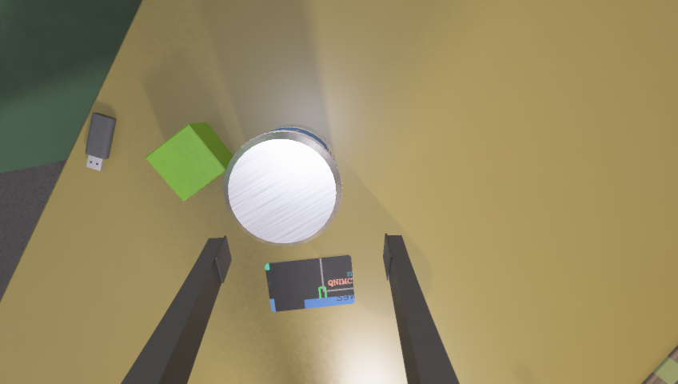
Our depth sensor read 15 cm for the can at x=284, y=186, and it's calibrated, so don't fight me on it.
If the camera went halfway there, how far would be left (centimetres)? 7.5 cm
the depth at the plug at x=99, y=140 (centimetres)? 21.1 cm
